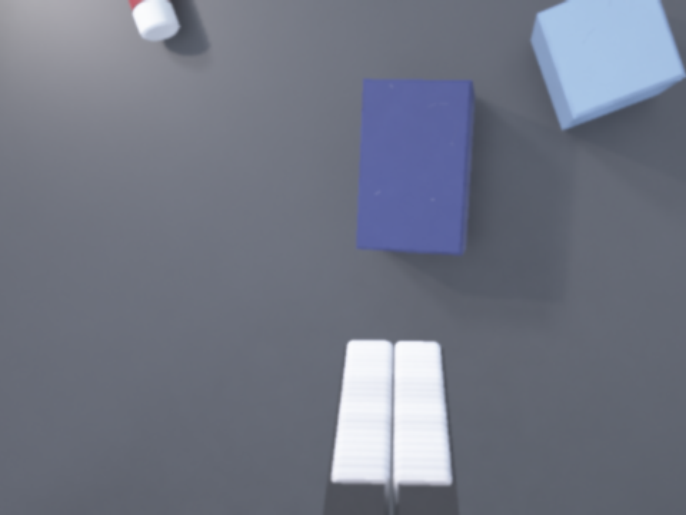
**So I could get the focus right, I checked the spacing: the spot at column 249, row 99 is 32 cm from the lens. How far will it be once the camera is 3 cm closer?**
That would be 29 cm.

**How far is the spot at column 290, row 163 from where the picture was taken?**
The depth is 32 cm.

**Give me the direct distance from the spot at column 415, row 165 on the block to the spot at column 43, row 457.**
Straight line: 28 cm.

